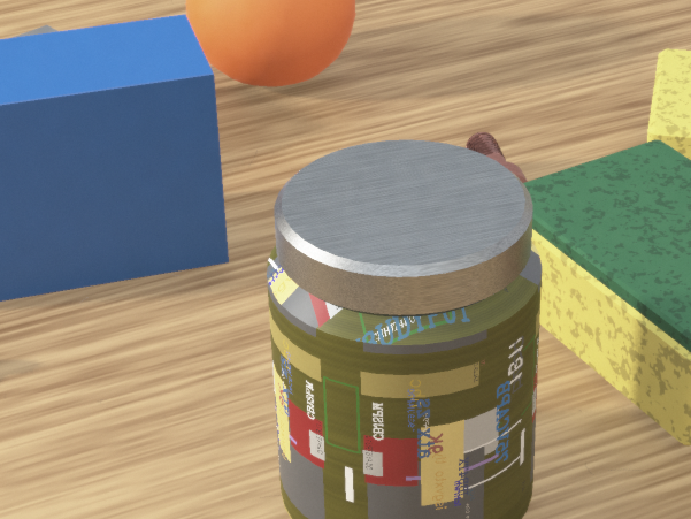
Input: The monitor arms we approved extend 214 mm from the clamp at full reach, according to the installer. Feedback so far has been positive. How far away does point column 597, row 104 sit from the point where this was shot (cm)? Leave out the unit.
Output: 69.3
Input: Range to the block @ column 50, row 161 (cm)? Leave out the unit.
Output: 56.4
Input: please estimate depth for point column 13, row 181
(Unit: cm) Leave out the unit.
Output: 56.4
